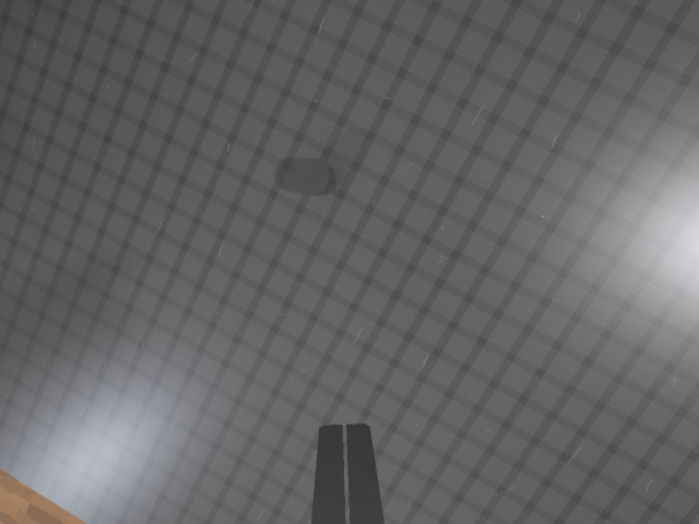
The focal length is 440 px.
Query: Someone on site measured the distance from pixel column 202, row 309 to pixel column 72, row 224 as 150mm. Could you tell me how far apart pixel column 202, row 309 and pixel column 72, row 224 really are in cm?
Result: 15 cm
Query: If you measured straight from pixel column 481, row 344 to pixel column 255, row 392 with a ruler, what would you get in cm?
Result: 20.9 cm
